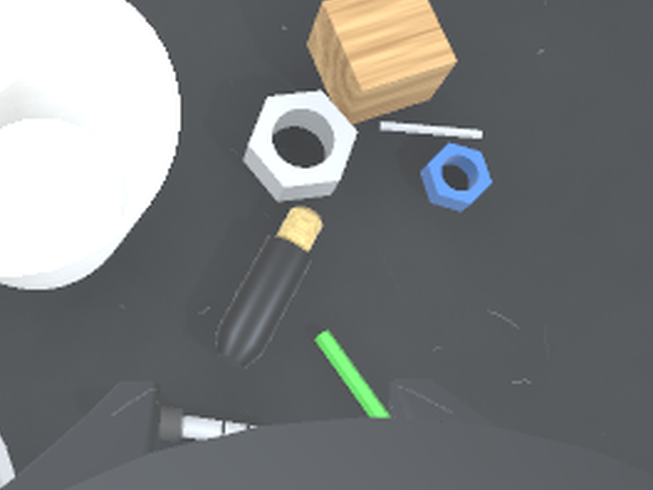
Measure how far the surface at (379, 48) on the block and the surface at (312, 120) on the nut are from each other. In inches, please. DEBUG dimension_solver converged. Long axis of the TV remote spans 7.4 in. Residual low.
It's about 1.4 in.

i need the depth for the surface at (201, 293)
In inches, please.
Its depth is about 13.1 in.

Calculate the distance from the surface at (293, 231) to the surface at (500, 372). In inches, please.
roughly 3.2 in

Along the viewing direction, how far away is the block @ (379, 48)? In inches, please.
The block @ (379, 48) sits about 12.9 in away.

